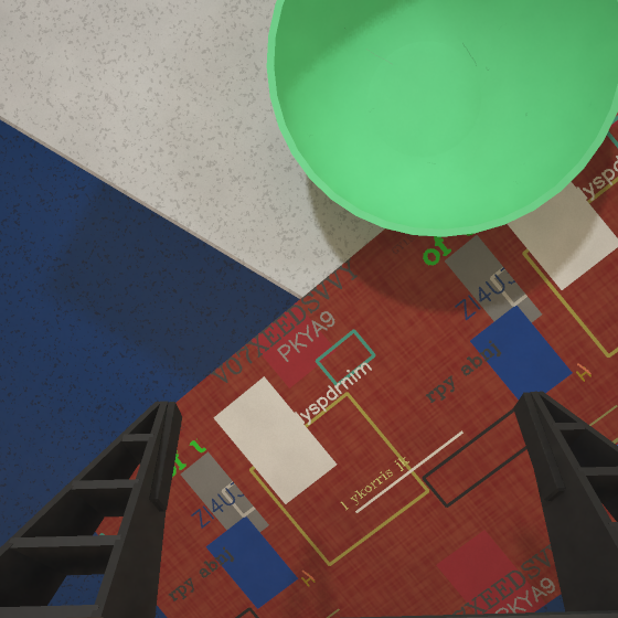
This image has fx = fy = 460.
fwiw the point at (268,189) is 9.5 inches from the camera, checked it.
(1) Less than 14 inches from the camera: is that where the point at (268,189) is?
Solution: Yep.
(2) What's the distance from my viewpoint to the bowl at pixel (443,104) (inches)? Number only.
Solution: 9
